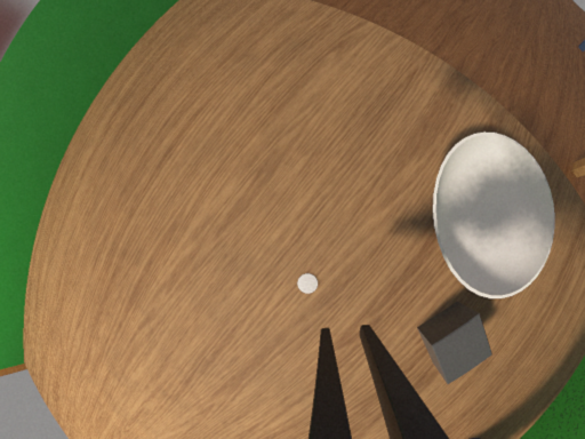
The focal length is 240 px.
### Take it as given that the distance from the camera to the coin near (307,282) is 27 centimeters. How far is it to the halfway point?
13.5 centimeters.

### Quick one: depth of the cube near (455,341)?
17.9 centimeters.

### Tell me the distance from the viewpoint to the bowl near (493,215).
22.6 centimeters.

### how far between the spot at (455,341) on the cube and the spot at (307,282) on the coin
17.3 centimeters.

